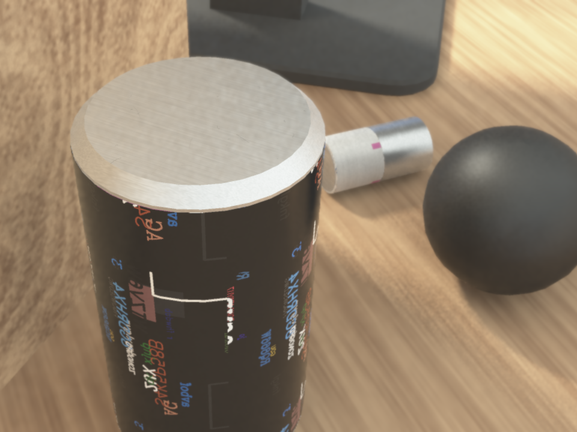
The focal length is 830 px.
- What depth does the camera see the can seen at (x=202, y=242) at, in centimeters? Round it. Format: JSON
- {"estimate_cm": 20}
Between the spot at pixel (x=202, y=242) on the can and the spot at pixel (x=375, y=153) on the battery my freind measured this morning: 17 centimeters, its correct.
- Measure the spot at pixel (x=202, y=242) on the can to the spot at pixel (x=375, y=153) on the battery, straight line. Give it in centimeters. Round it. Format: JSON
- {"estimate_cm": 17}
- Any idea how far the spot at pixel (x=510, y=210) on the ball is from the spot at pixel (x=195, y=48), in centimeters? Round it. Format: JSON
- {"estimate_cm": 21}
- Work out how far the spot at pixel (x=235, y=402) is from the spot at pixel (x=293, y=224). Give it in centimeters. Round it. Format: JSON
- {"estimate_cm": 6}
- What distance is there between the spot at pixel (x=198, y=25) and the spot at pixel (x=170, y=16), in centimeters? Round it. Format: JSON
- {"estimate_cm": 14}
